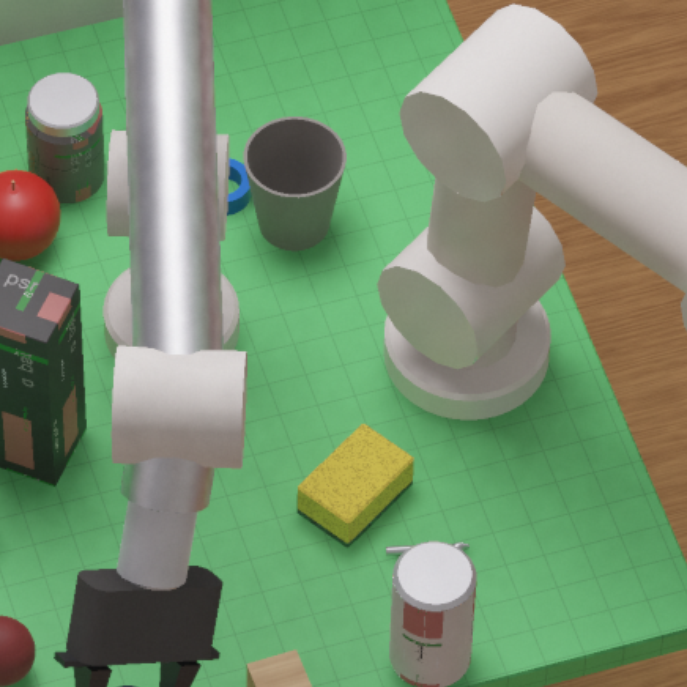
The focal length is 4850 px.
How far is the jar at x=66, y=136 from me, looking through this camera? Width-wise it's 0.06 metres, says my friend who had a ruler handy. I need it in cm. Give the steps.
Physical size: about 6.0 cm (from the question)
Endpoints: (27, 139), (103, 136)
Apparent size = sqrt((103 - 27)^2 + (139 - 136)^2) = 76 px
Distance from the camera = focal length * physical size / apparent size = 4850 * 6.0 / 76 = 382.9 cm
